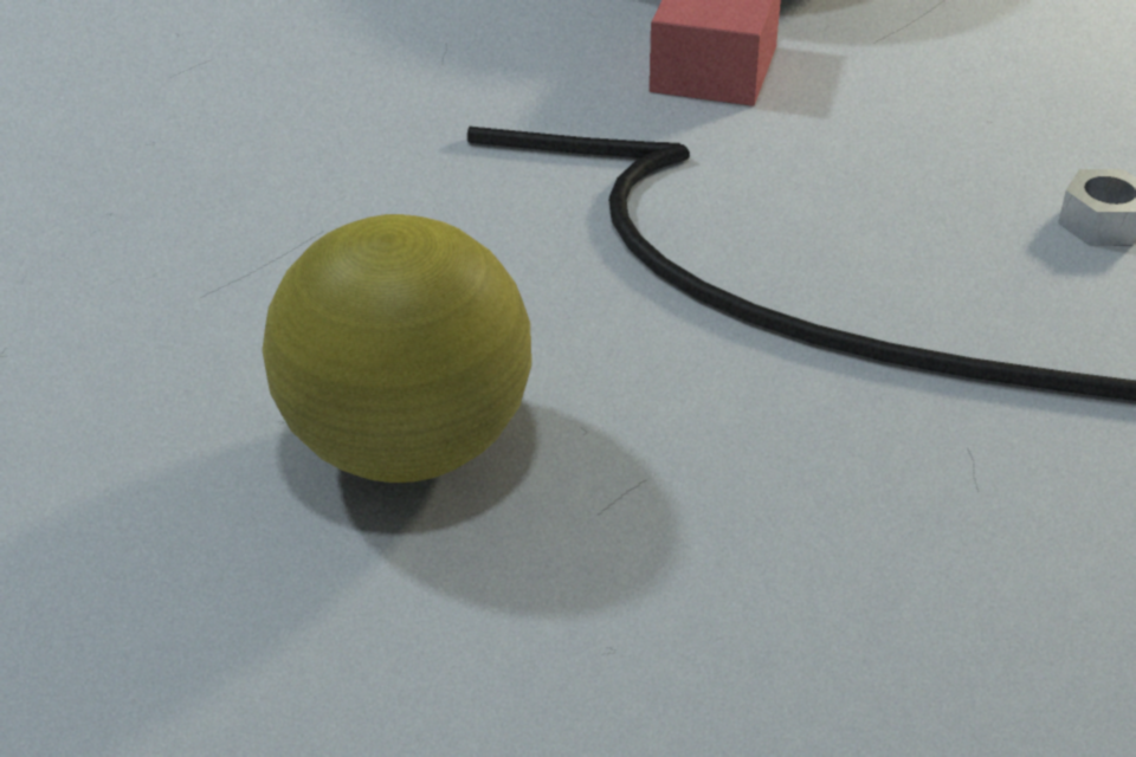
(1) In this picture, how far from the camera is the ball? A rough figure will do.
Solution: 40 cm
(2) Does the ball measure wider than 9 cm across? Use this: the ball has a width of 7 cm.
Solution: no
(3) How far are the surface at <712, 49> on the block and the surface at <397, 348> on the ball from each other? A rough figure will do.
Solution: 24 cm
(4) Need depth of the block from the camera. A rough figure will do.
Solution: 58 cm
